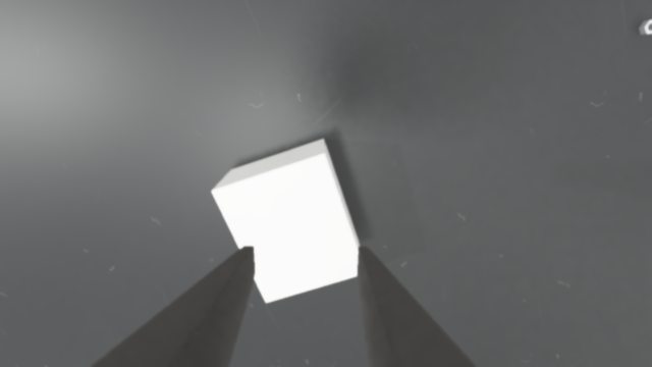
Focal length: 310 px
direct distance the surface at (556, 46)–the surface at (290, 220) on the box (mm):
258
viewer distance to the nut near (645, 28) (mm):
245
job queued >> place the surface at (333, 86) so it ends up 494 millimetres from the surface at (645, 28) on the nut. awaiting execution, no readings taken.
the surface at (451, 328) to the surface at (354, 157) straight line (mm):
230
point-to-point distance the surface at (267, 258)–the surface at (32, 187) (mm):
231
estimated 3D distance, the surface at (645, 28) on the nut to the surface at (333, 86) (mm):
251
